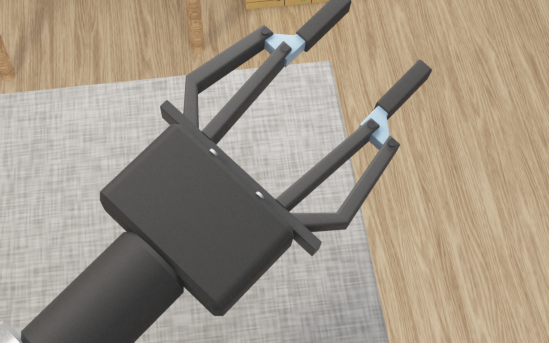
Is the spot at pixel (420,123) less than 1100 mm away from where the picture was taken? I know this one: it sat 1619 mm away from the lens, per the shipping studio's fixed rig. No
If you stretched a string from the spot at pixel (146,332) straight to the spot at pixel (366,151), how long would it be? ~1091 mm
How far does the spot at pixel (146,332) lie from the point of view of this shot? ~529 mm
